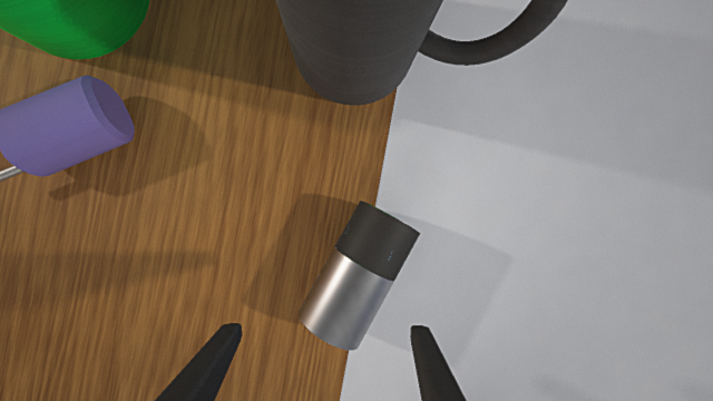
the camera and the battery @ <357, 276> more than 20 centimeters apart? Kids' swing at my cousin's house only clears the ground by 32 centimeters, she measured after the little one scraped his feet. no
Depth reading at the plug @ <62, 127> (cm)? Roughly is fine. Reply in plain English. Depth: 14 centimeters.
